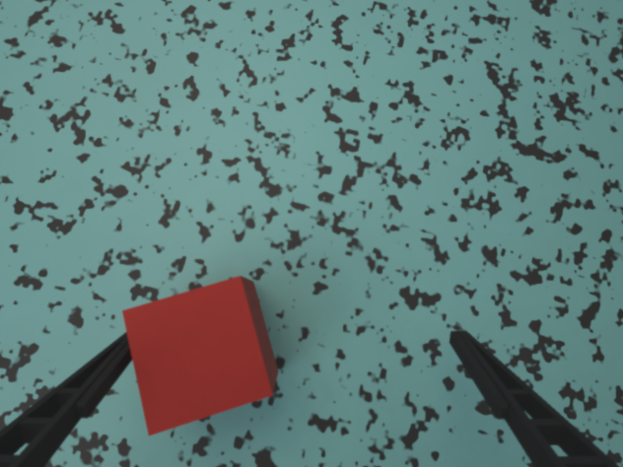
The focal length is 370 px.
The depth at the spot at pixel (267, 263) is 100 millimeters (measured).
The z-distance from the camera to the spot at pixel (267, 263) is 100 millimeters.
